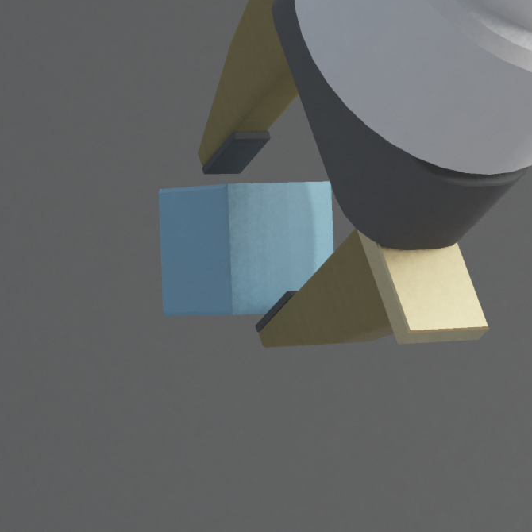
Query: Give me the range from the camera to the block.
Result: 84 cm
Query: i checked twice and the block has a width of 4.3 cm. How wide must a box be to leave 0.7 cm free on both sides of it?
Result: 5.7 cm
